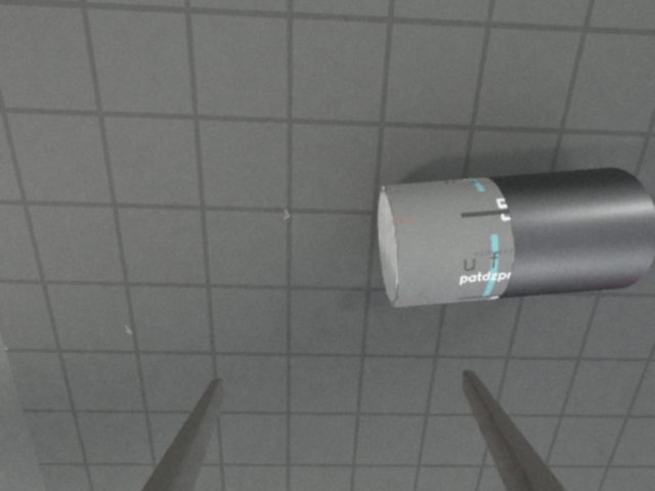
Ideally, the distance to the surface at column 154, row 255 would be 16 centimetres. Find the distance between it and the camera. 12.5 centimetres.
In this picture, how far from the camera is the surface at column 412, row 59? 10.7 centimetres.
